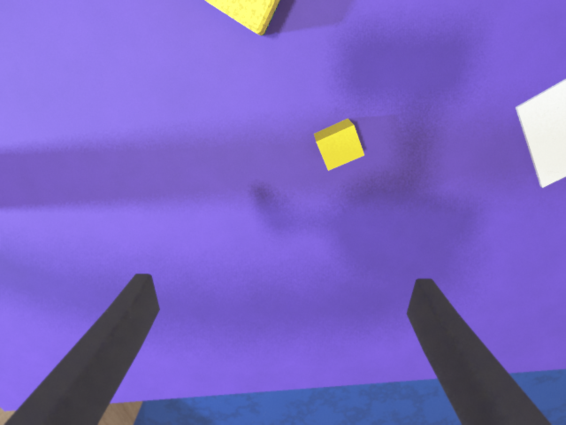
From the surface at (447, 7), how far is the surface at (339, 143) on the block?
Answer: My estimate is 4.3 in.
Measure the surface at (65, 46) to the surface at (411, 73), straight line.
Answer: They're about 9.5 in apart.
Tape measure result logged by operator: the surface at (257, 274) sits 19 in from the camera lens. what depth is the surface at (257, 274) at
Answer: 19 in.
